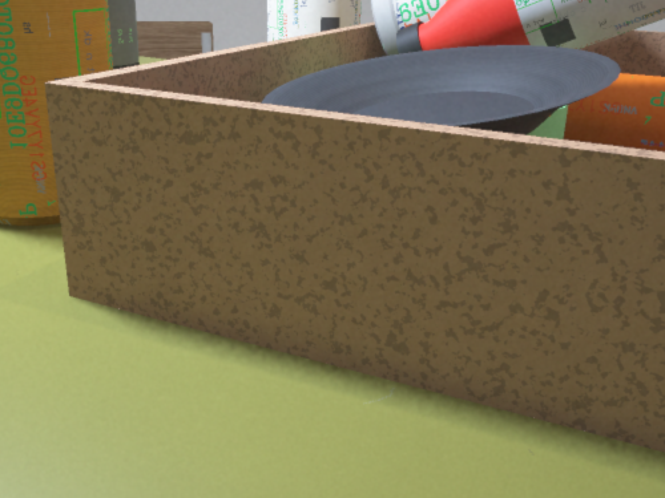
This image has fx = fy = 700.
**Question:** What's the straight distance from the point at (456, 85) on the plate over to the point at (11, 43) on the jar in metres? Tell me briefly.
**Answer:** Just about 0.19m.

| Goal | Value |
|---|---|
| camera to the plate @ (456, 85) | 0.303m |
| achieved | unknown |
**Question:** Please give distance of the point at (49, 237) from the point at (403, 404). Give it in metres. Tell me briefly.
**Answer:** Straight line: 0.18m.

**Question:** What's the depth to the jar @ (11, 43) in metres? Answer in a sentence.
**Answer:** Its depth is about 0.272m.

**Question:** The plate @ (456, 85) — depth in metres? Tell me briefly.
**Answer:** About 0.319m from the camera.

